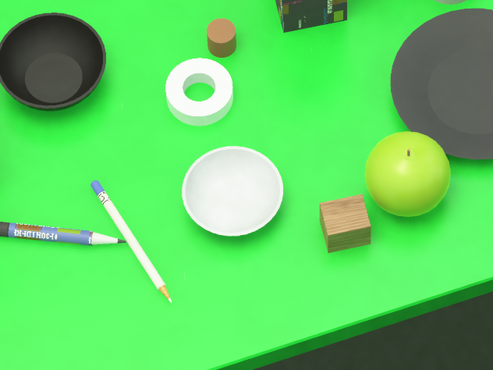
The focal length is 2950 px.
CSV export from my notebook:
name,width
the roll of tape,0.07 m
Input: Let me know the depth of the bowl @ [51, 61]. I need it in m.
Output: 3.16 m
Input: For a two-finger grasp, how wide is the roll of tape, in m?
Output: 0.07 m
